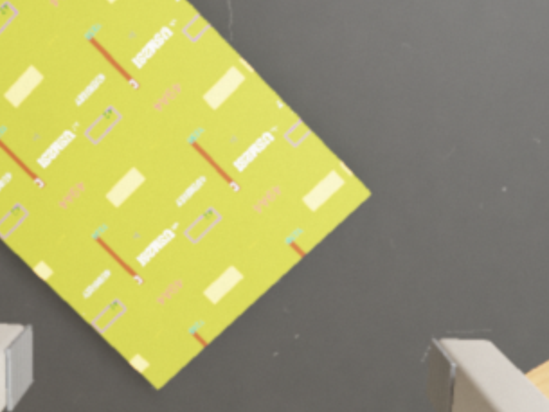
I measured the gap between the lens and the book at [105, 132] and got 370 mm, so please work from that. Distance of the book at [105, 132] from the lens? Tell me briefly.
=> That's given as 370 mm.
